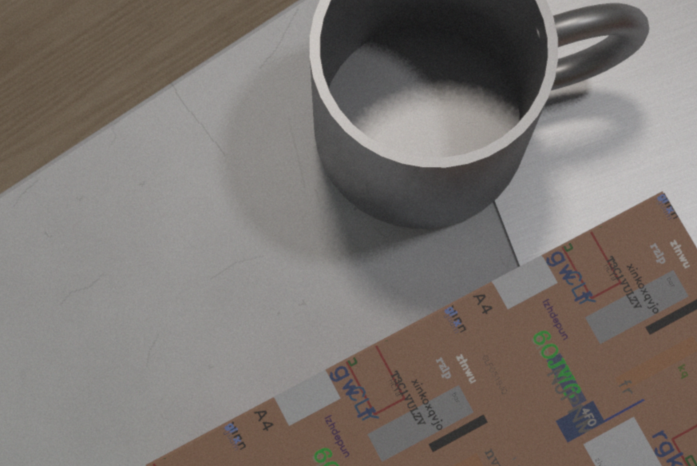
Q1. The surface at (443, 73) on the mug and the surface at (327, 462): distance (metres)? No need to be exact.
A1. 0.14 m

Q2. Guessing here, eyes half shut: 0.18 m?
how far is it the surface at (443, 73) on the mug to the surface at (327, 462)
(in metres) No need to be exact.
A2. 0.14 m

